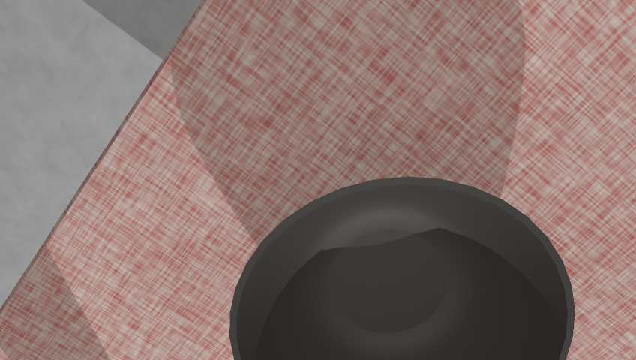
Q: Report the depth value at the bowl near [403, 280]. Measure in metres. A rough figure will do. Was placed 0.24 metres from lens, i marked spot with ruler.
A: 0.24 metres
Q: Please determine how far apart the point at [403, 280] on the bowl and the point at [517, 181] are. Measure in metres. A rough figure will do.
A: 0.07 metres
